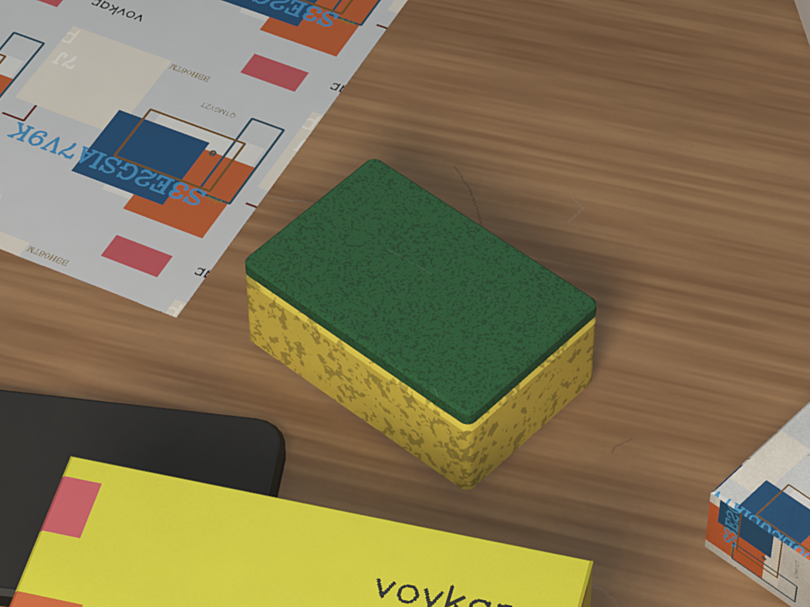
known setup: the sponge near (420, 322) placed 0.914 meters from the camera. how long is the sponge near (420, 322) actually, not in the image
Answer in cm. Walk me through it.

Depth = 91.4 cm (from the question)
Edges: (287, 225), (555, 413)
Size in the image = sqrt((555 - 287)**2 + (413 - 225)**2) = 327 px
Focal length ~ 3180 px
Real size = depth * size in the image / focal length = 91.4 * 327 / 3180 = 9.4 cm
